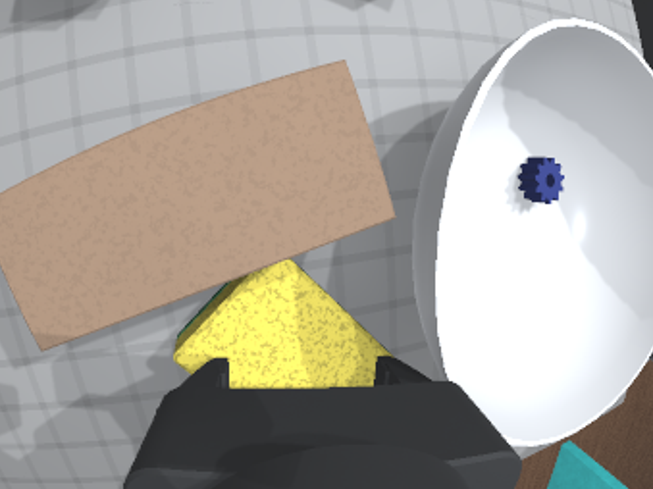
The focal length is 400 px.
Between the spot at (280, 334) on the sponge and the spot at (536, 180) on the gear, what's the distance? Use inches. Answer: 6.3 in
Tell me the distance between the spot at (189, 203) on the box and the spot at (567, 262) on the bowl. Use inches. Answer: 9.4 in
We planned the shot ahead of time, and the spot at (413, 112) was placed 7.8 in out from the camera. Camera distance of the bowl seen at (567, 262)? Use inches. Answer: 9.3 in
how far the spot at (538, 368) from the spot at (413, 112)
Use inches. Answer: 6.4 in
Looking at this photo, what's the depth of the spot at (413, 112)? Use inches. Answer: 7.8 in
